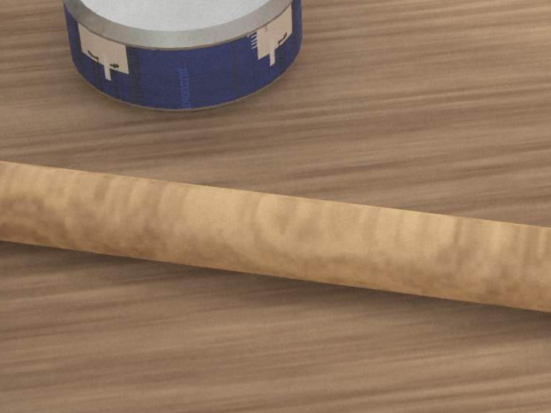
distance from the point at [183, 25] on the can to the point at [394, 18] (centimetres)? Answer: 9.7 centimeters
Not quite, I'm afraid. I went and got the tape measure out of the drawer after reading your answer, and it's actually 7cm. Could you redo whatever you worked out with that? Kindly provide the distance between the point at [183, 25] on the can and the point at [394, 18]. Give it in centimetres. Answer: 7 centimeters
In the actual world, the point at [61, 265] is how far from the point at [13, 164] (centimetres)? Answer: 2.5 centimeters
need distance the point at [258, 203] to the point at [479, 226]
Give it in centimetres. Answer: 4.8 centimeters
